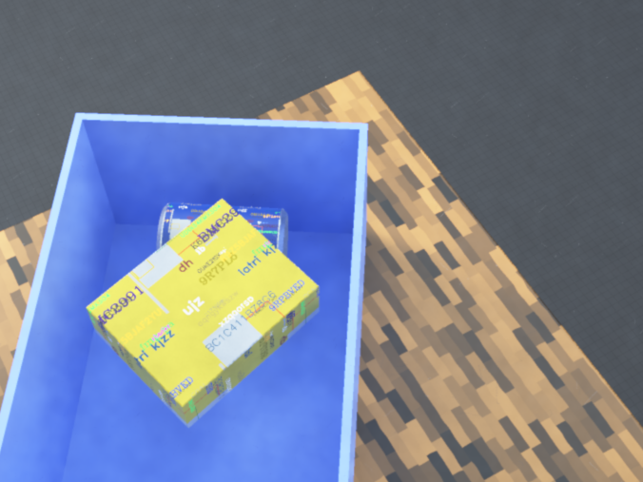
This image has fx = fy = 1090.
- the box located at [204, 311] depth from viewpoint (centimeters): 85.8
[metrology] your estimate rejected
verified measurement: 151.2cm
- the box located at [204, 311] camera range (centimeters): 151.2
